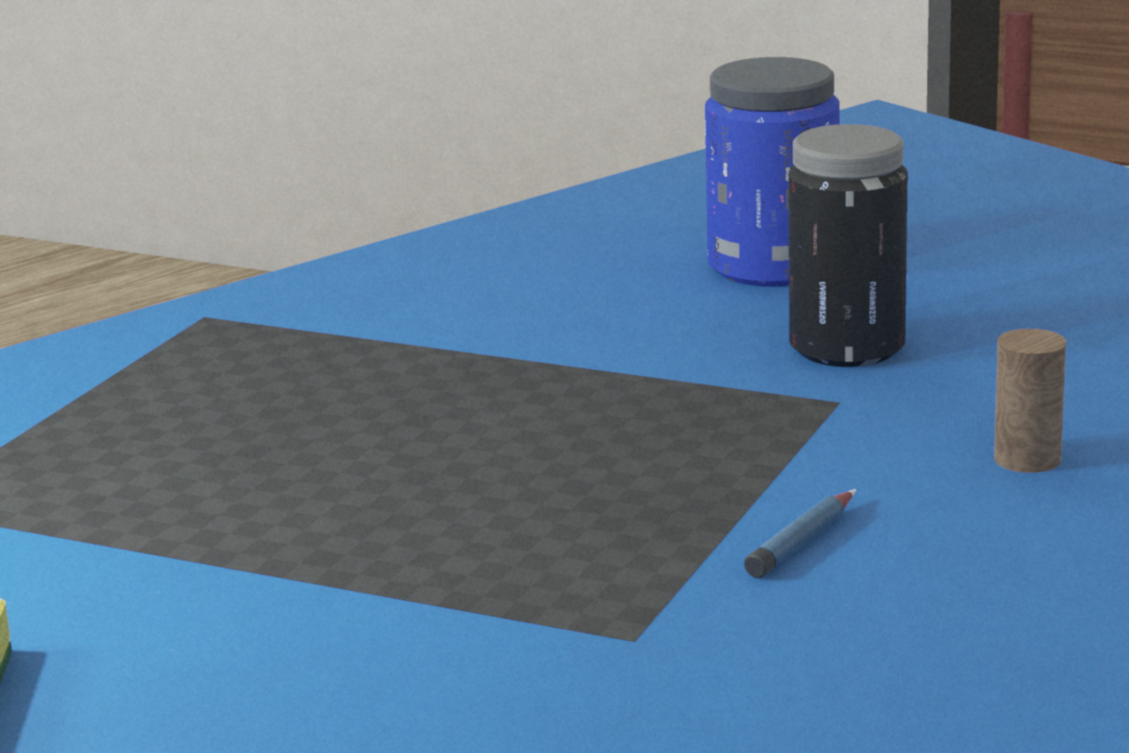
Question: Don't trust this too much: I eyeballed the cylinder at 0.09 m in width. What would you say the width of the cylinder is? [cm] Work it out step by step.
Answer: Depth ~ 128.0 cm
Endpoints: (996, 399), (1063, 402)
Size in pixels = sqrt((1063 - 996)**2 + (402 - 399)**2) = 67 px
Focal length ~ 2470 px
Real size = depth * size in pixels / focal length = 128.0 * 67 / 2470 = 3.5 cm
